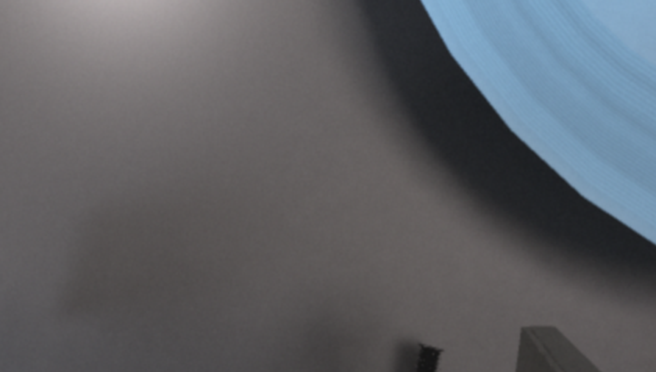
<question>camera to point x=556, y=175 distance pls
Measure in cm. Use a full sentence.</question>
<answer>The camera sees point x=556, y=175 at a depth of 18.6 cm.</answer>
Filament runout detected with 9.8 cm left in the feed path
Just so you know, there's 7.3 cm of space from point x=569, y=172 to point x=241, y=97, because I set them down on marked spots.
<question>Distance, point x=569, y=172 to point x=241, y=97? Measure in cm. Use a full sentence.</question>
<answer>Going straight from point x=569, y=172 to point x=241, y=97 covers 7.3 cm.</answer>
